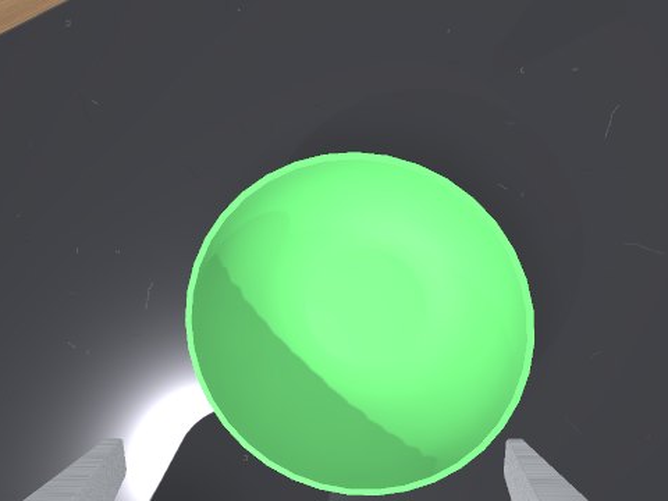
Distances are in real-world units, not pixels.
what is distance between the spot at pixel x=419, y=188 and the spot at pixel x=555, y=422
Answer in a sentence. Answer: From the spot at pixel x=419, y=188 to the spot at pixel x=555, y=422 it is 145 mm.
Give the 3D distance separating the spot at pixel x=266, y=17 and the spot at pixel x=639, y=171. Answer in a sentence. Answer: A straight line from the spot at pixel x=266, y=17 to the spot at pixel x=639, y=171 would be 202 mm long.
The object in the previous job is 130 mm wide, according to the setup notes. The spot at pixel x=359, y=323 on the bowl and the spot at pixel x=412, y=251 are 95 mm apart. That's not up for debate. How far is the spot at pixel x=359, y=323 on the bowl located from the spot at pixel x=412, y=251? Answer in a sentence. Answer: The direct distance between the spot at pixel x=359, y=323 on the bowl and the spot at pixel x=412, y=251 works out to 95 mm.
